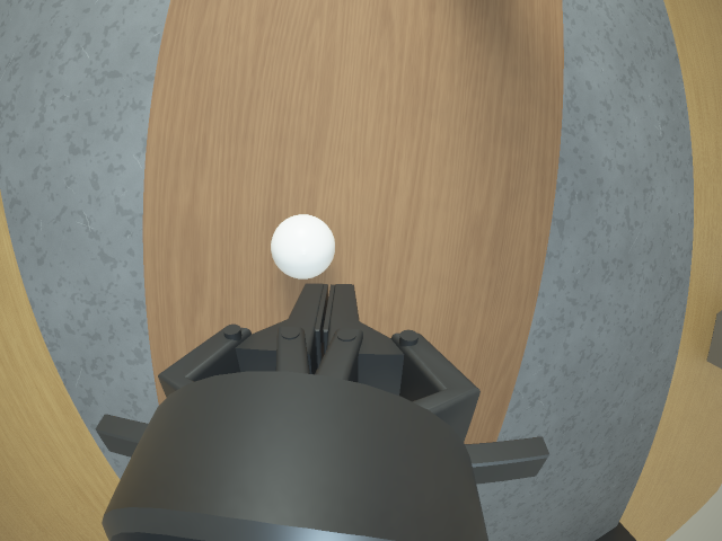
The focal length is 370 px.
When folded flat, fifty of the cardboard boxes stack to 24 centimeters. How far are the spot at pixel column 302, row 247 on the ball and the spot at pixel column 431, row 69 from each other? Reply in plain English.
A straight line from the spot at pixel column 302, row 247 on the ball to the spot at pixel column 431, row 69 would be 16.7 centimeters long.
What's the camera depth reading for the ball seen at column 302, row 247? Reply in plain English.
The distance between the lens and the ball seen at column 302, row 247 is 21.9 centimeters.
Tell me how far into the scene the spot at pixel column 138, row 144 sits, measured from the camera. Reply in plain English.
Seen from the camera, the spot at pixel column 138, row 144 lies at a depth of 22.1 centimeters.
